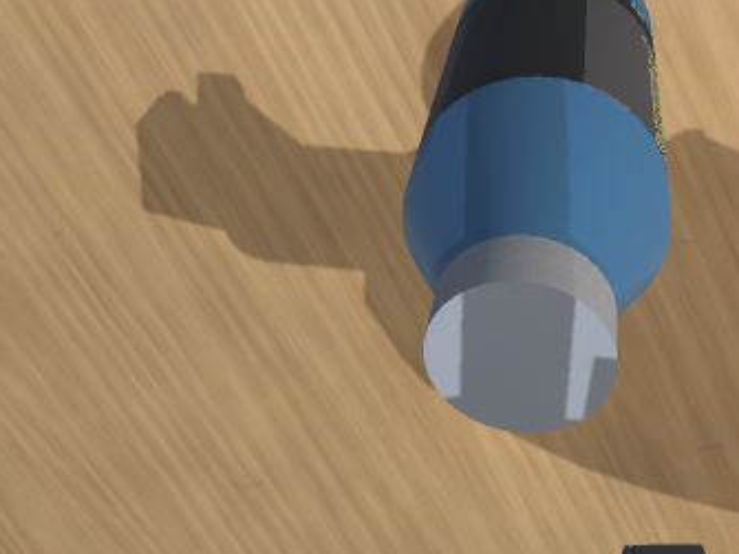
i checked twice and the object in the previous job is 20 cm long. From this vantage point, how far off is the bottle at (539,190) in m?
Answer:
It's 0.181 m away.
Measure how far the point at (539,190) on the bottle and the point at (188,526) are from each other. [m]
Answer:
Around 0.274 m.
